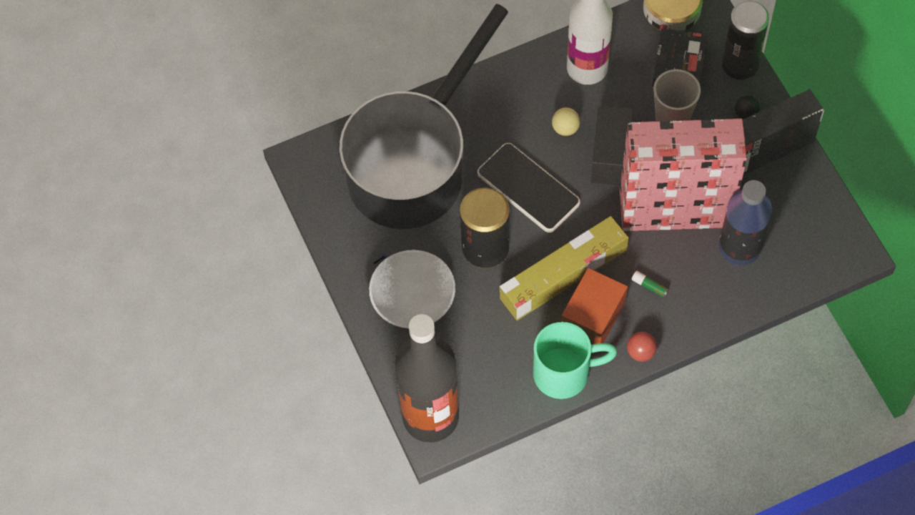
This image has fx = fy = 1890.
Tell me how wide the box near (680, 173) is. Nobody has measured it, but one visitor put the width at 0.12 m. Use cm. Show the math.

Depth ≈ 250.4 cm
Opposite edges: (622, 176), (743, 172)
Size in pixels = √((743 − 622)² + (176 − 172)²) = 121 px
Physical size = depth × size in pixels ÷ focal length = 250.4 × 121 ÷ 1890 = 16.0 cm
